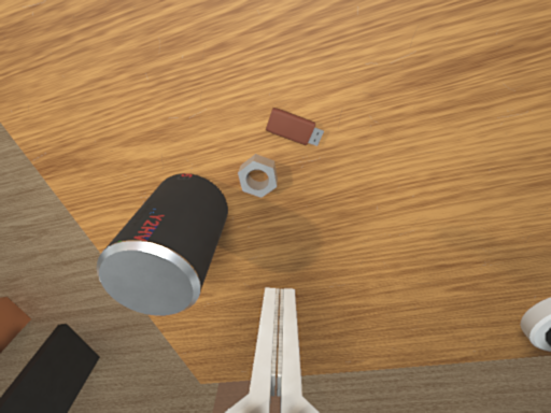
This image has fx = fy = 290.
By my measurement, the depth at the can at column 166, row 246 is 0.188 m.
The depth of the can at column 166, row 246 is 0.188 m.
